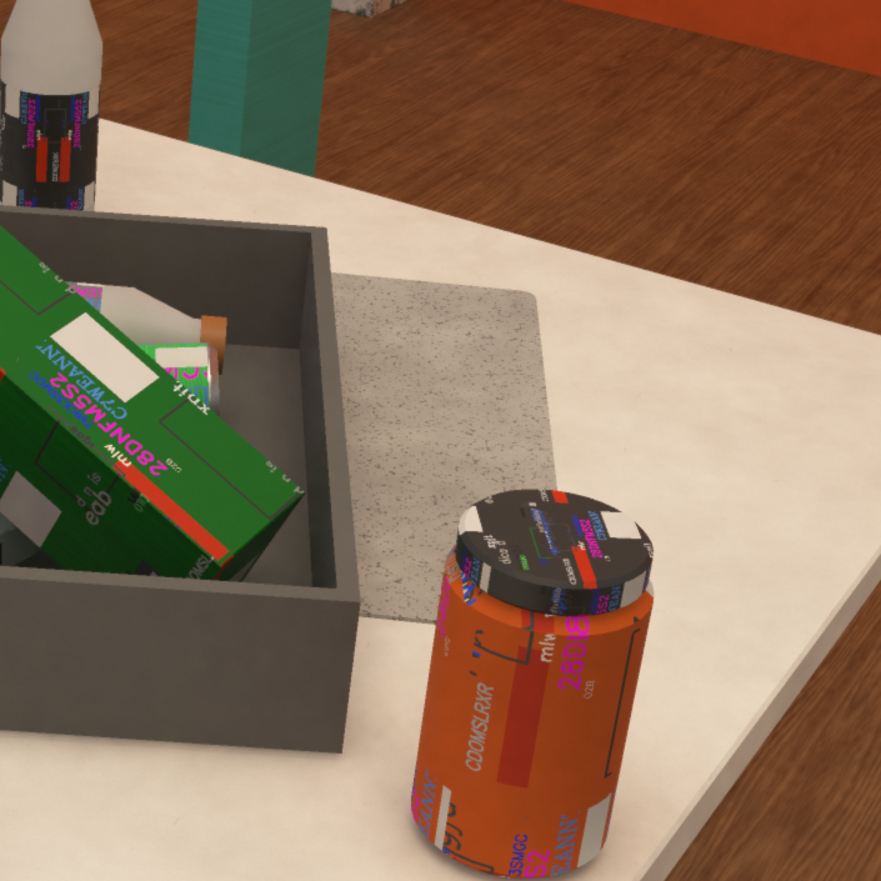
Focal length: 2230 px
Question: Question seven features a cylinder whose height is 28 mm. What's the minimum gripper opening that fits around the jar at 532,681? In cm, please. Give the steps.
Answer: Distance from the camera ~ 84.9 cm
Endpoints: (430, 669), (633, 698)
Span in pixels = sqrt((633 - 430)**2 + (698 - 669)**2) = 205 px
True span = distance from the camera * span in pixels / focal length = 84.9 * 205 / 2230 = 7.8 cm
